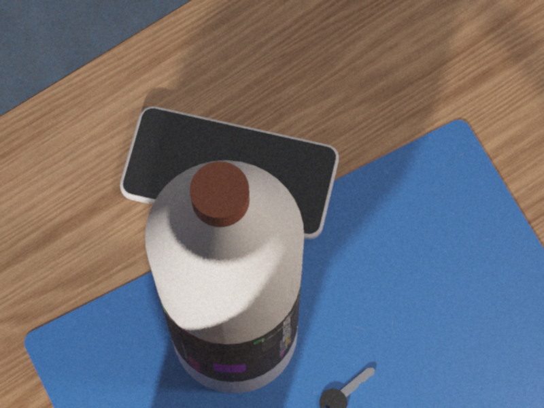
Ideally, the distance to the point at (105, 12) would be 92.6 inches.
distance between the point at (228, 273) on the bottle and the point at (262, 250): 0.9 inches.
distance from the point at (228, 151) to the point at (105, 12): 39.9 inches.
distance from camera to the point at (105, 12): 79.8 inches.
